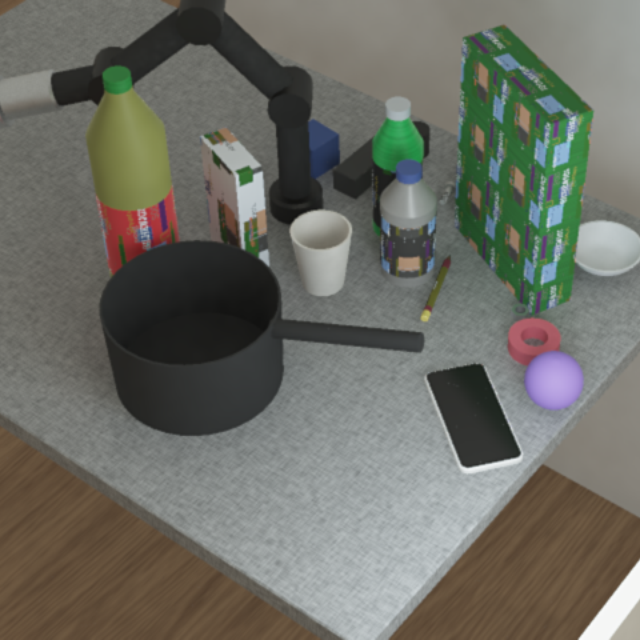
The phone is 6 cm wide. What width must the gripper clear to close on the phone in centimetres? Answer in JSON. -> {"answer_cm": 6}
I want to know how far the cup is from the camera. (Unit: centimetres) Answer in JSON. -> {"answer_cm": 143}
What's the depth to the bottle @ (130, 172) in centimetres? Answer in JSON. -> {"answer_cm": 135}
